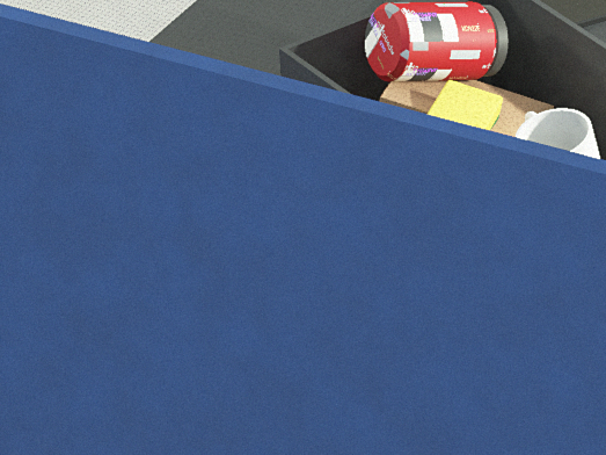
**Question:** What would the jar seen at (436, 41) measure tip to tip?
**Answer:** 0.14 m

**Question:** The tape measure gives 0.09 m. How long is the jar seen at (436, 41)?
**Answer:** 0.09 m

